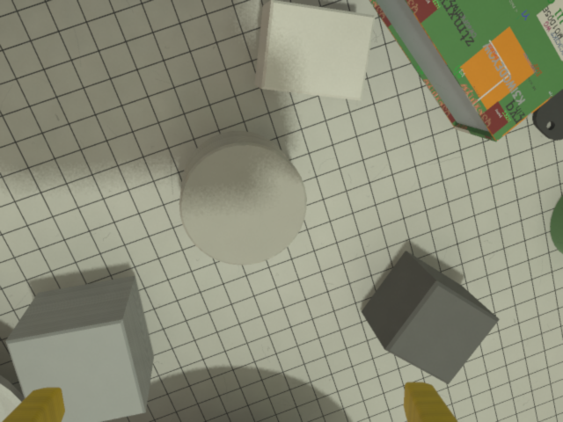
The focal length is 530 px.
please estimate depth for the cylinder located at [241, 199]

20 cm

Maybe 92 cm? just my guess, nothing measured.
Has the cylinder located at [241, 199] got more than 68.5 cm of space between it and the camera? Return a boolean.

false

